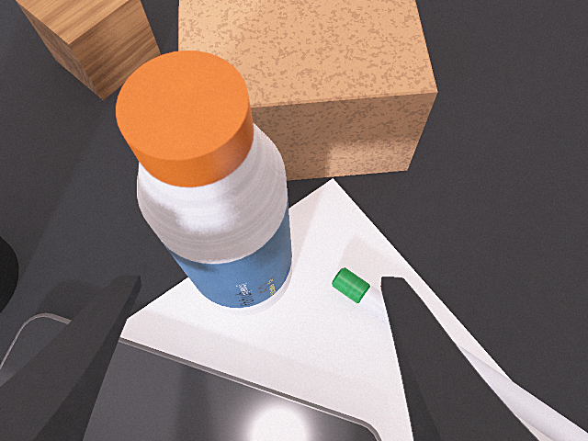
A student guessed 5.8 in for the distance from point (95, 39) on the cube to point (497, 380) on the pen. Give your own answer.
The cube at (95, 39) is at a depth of 9.2 in.
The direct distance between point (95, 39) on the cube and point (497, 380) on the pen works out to 9.2 in.
